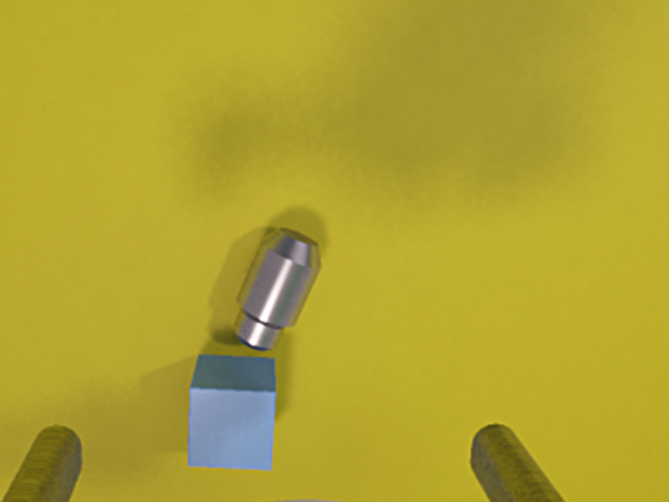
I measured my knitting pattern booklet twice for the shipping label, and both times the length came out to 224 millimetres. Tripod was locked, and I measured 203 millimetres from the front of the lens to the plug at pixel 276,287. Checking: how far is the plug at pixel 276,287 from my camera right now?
203 millimetres
